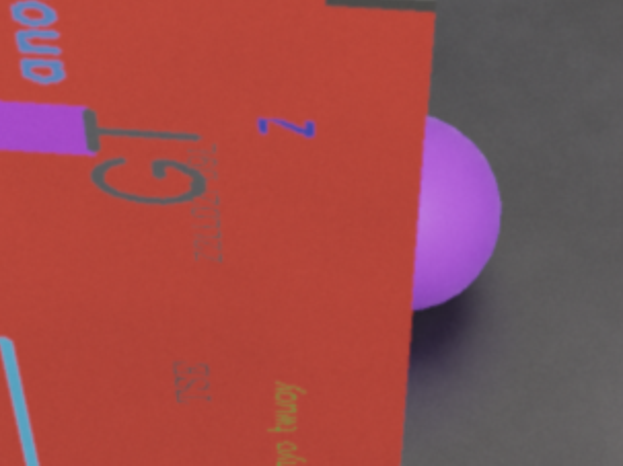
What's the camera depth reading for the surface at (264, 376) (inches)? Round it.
Somewhere near 11 inches.
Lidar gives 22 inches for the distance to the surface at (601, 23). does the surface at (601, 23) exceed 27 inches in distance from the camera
No
